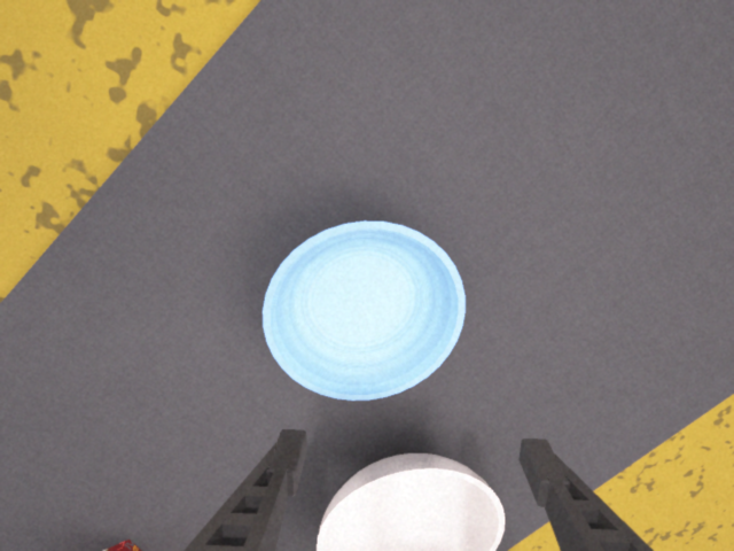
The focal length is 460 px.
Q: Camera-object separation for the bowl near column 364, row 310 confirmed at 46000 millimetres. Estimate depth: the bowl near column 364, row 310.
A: About 207 millimetres, going by the photo. Is 46000 millimetres a typo?
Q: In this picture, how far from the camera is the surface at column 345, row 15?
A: about 162 millimetres
